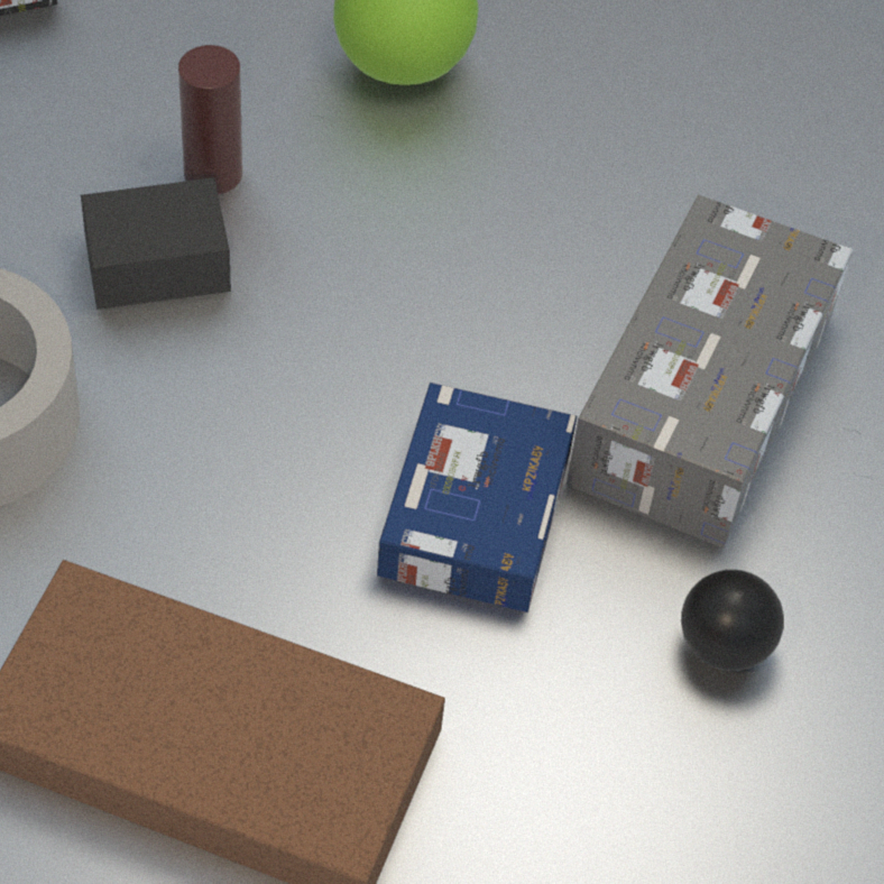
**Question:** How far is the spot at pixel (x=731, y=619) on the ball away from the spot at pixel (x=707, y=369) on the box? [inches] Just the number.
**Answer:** 4.8

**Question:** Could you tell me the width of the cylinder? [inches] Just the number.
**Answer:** 1.1

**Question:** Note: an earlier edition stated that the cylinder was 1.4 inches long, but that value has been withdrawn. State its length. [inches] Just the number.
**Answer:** 2.6

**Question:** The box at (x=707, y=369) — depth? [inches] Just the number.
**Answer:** 37.6

